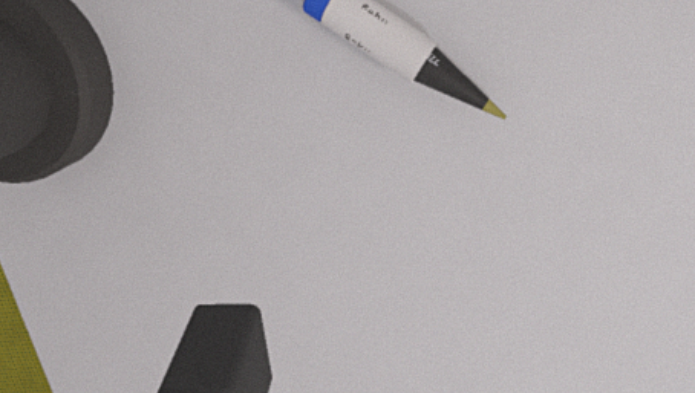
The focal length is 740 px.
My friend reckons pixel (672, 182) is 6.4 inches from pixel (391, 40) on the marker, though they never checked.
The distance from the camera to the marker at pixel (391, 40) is 11 inches.
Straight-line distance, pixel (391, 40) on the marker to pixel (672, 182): 5 inches.
